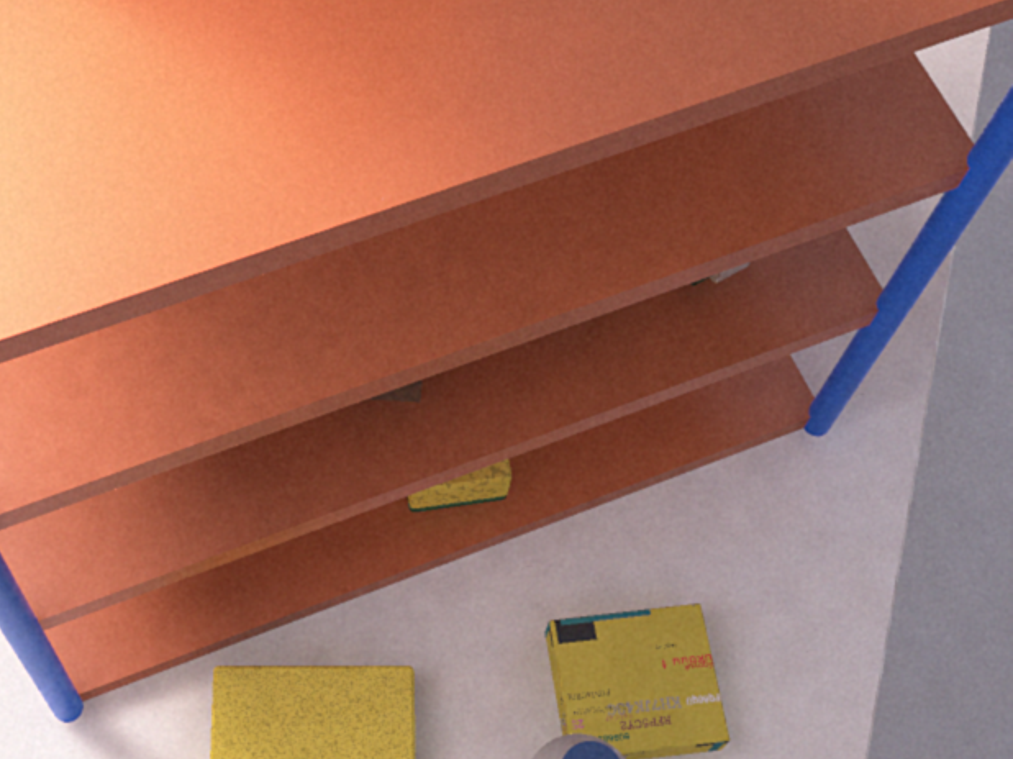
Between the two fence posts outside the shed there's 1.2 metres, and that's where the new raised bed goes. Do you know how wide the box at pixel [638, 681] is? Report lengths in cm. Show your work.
Distance from the camera ≈ 91.6 cm
Opposite edges: (555, 694), (715, 675)
Apparent size = sqrt((715 - 555)^2 + (694 - 675)^2) = 161 px
Focal length ≈ 1680 px
Actual size = distance from the camera * apparent size / focal length = 91.6 * 161 / 1680 = 8.8 cm
